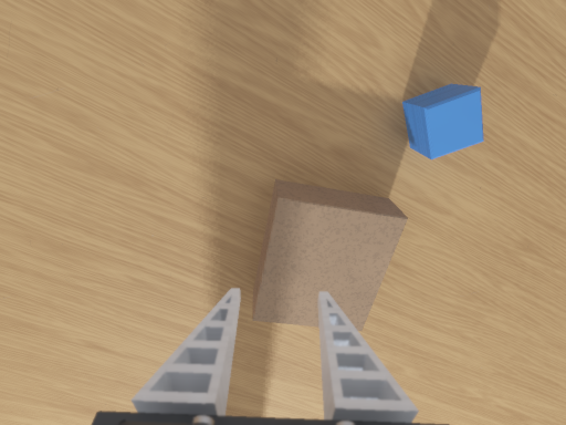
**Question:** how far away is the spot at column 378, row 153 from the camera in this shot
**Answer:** 22.8 cm.

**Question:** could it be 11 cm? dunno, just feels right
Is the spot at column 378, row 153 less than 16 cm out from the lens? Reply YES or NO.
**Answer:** NO.

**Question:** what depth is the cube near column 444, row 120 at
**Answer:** 18.7 cm.

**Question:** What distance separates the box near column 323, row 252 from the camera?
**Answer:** 21.9 cm.

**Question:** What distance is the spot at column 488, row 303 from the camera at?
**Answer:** 30.2 cm.

